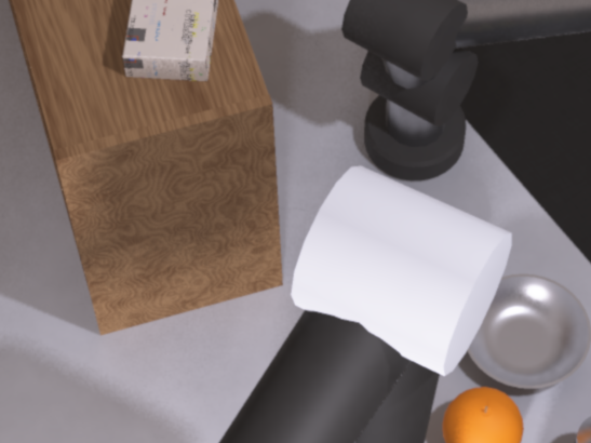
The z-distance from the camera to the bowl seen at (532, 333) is 1.7 m.
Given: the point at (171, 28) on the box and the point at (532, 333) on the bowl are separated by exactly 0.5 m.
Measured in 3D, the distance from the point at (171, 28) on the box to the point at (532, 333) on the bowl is 0.5 m.
